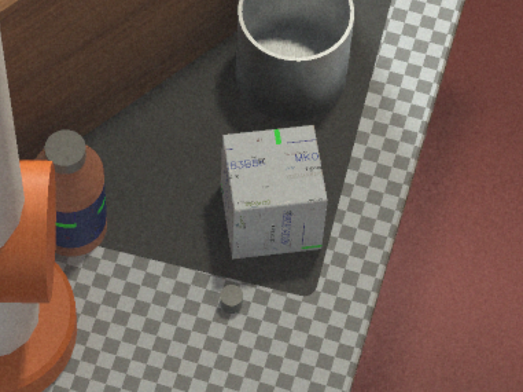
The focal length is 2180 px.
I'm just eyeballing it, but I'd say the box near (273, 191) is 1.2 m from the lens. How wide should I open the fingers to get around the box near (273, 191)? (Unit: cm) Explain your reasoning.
Depth ≈ 163.8 cm
Opposite edges: (222, 197), (324, 185)
Span in pixels = √((324 − 222)² + (197 − 185)²) = 103 px
Physical span = depth × span in pixels ÷ focal length = 163.8 × 103 ÷ 2180 = 7.7 cm
